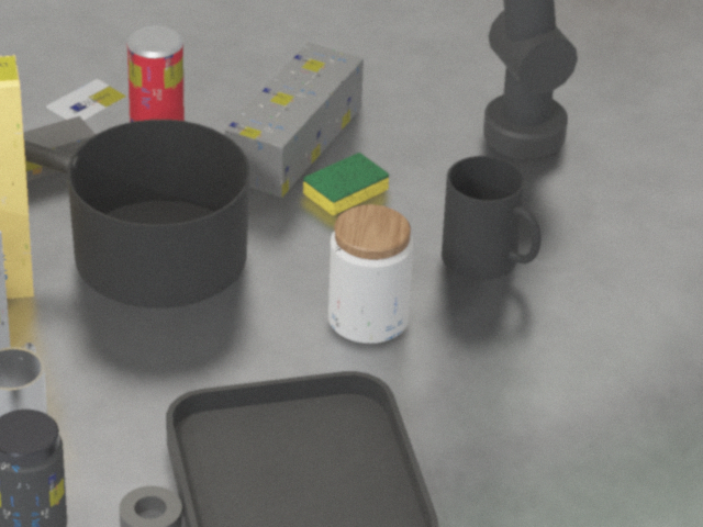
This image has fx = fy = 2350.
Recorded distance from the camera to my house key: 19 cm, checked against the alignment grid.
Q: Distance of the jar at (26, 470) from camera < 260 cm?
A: Yep.
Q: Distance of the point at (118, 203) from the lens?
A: 270 cm.
